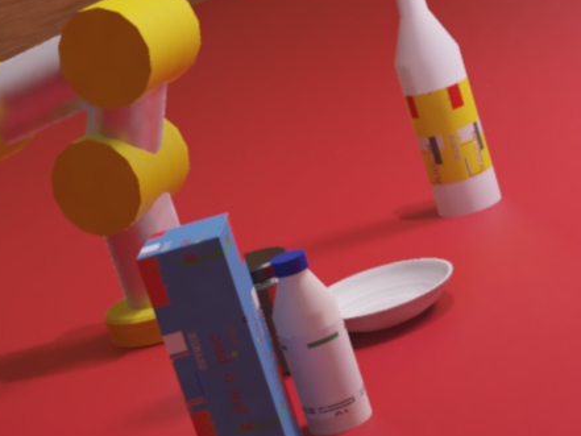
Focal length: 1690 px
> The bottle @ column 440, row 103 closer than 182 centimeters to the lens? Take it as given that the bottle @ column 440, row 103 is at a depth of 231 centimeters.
No
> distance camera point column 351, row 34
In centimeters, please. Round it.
447 centimeters
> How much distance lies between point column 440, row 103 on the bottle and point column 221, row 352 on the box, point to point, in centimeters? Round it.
82 centimeters
